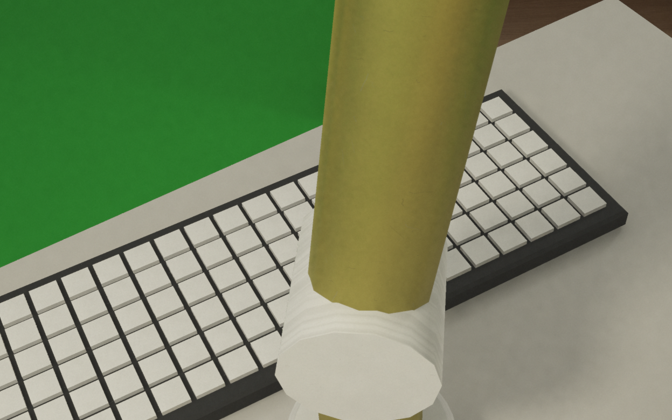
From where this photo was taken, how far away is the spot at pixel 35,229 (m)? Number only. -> 1.629
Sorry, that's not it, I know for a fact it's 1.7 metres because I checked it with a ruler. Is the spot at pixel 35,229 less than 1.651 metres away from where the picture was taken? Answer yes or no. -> no
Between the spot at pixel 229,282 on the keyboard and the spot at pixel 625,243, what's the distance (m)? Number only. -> 0.244
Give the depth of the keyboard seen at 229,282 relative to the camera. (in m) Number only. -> 0.563
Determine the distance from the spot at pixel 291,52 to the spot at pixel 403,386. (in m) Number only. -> 1.677
